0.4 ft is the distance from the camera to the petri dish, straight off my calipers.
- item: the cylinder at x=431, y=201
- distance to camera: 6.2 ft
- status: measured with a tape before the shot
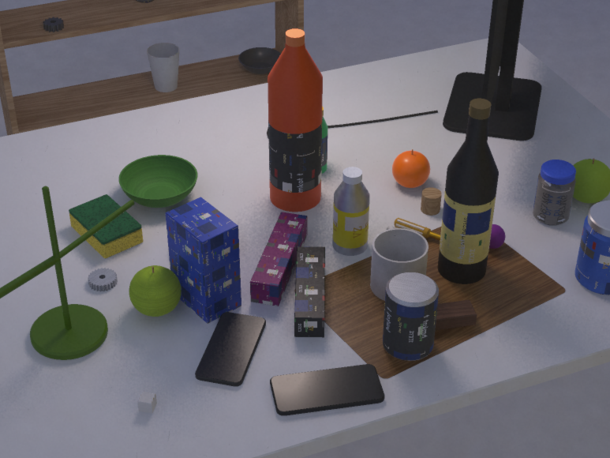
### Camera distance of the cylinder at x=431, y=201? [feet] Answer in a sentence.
It's 6.2 ft away.

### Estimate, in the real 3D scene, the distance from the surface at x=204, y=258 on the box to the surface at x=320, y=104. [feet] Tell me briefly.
1.2 ft

